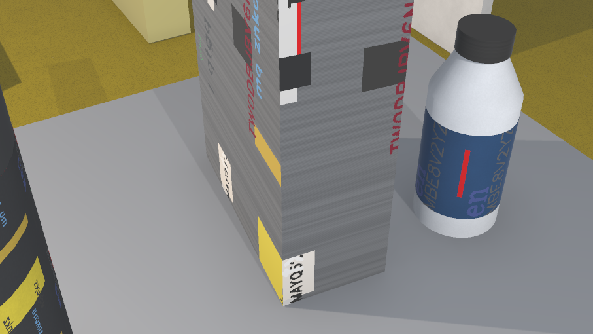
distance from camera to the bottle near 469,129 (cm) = 37.1
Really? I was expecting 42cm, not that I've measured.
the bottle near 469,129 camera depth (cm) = 37.1
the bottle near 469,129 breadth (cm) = 5
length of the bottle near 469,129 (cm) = 13.1
